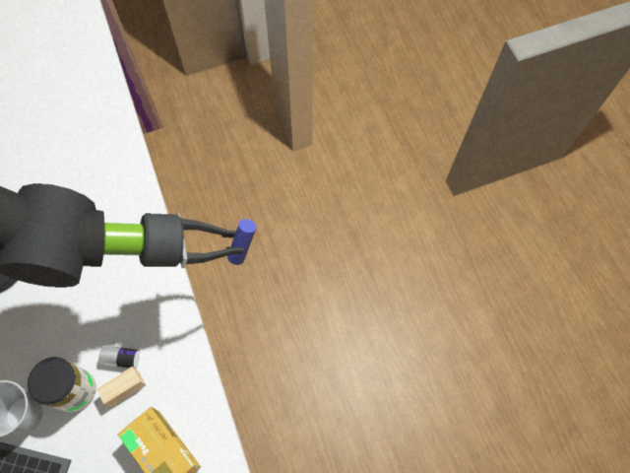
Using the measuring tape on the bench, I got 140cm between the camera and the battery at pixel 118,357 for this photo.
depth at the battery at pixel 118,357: 140cm
